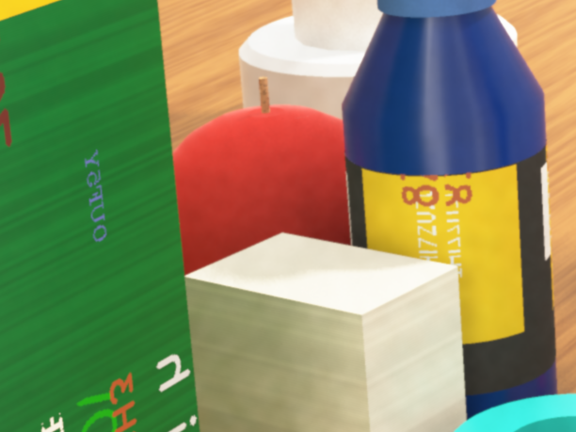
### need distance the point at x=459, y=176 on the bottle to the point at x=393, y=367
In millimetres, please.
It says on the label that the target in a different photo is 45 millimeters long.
~53 millimeters

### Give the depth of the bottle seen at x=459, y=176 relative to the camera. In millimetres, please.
~538 millimeters

